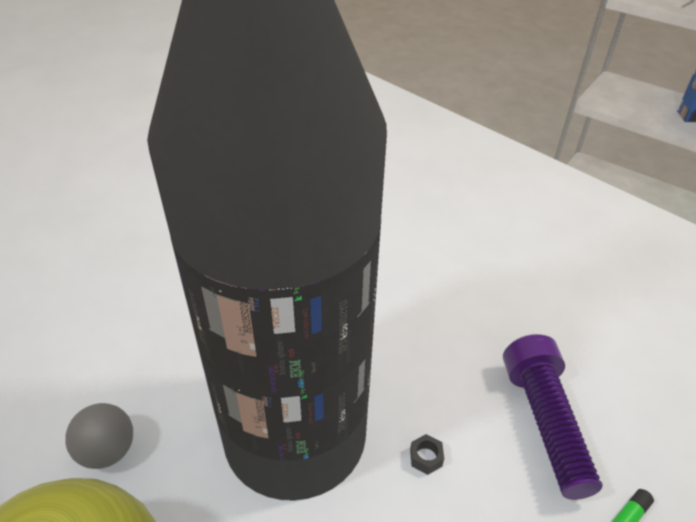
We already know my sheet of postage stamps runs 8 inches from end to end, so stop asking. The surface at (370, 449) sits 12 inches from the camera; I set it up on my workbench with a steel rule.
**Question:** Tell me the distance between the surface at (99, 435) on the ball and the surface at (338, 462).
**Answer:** approximately 4.3 inches

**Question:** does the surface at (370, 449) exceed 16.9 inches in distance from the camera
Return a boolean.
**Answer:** false

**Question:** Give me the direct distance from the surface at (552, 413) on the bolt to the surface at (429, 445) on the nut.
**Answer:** approximately 2.4 inches

